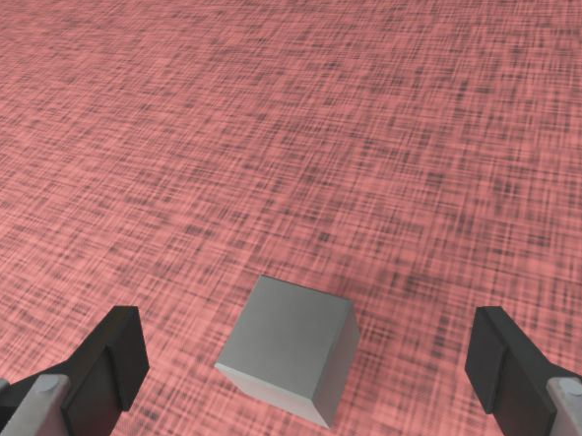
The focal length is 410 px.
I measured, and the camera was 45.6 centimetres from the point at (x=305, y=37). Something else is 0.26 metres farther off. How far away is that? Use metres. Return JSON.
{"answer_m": 0.716}
